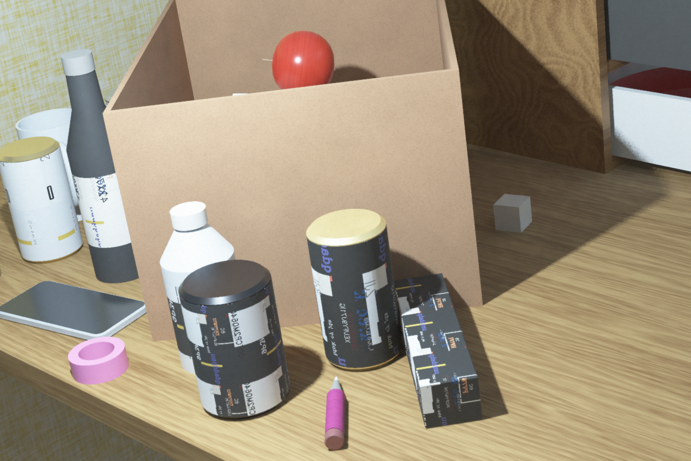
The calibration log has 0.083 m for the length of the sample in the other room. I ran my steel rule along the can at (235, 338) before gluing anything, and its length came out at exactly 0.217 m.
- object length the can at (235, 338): 0.217 m
